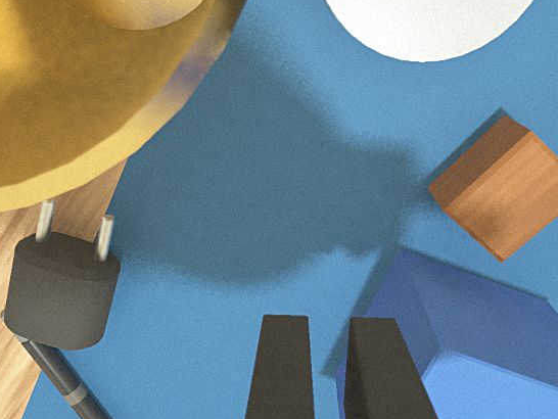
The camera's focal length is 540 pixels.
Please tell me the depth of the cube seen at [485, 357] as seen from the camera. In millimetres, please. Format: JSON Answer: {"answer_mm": 135}
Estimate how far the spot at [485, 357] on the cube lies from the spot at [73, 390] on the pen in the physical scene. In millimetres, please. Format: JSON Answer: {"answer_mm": 145}
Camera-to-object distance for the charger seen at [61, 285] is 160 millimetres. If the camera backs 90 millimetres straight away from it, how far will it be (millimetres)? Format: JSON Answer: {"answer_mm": 250}
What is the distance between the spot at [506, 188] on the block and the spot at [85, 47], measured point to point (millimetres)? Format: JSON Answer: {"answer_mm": 112}
